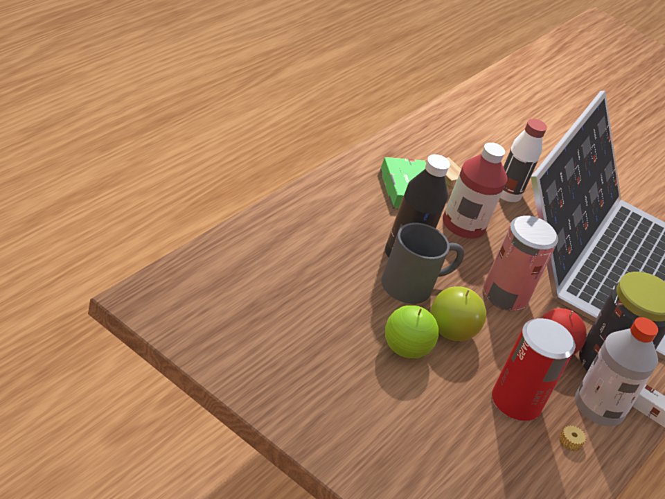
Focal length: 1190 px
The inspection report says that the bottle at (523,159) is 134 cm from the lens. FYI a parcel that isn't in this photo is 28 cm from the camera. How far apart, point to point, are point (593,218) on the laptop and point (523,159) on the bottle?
It comes to 10 cm.
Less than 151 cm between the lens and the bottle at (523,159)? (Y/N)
Y
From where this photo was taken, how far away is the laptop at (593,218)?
The camera is 134 cm from the laptop at (593,218).
